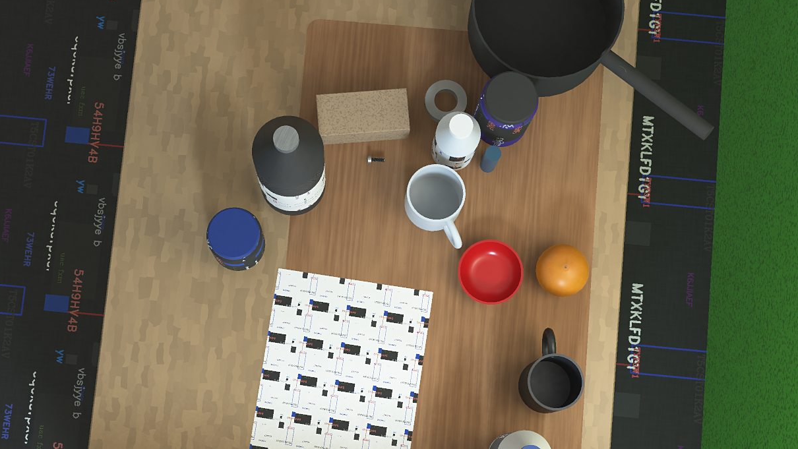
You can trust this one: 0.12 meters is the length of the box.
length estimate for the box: 0.12 meters
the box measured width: 0.07 meters
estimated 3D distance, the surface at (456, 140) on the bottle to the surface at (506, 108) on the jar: 0.08 meters
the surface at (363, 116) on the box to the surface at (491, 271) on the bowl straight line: 0.27 meters
